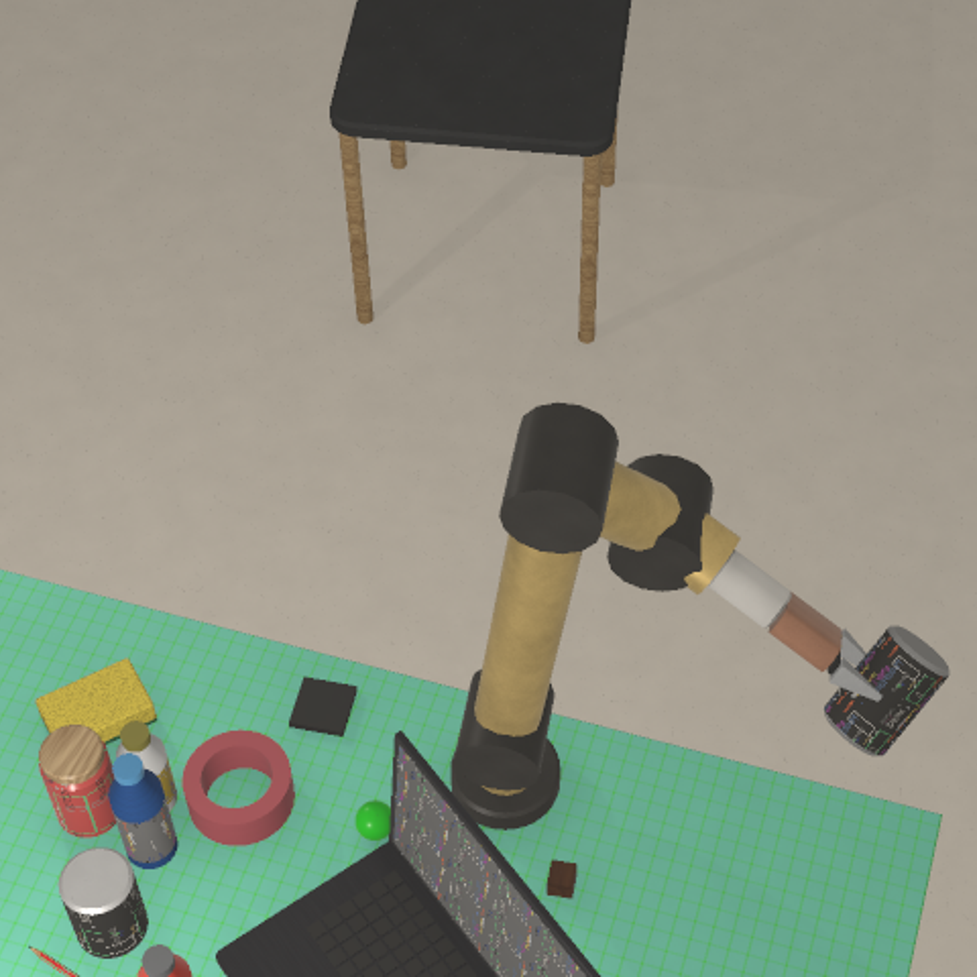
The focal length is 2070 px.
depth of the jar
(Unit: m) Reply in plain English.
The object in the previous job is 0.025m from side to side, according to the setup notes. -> Roughly 2.13m.
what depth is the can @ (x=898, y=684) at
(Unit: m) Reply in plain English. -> The camera is 1.97m from the can @ (x=898, y=684).
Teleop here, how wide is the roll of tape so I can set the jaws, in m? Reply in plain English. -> Looks like 0.11m.
